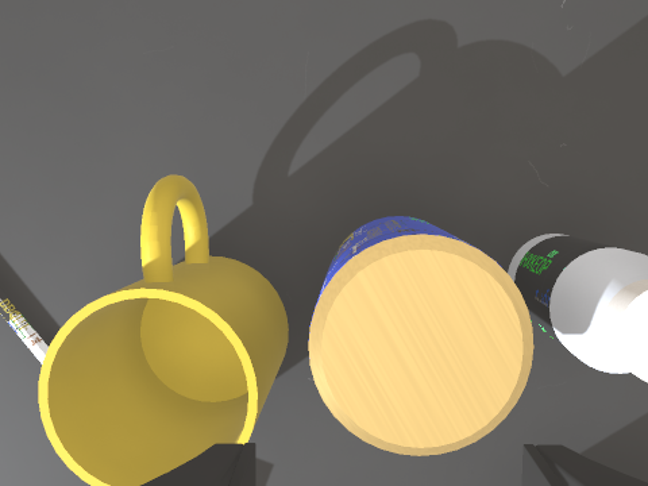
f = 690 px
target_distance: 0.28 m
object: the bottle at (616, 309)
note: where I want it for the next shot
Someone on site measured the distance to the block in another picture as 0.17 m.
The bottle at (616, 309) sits 0.2 m from the camera.
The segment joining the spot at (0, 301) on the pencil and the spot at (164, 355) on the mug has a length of 0.08 m.
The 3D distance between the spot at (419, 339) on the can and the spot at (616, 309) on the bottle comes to 0.06 m.
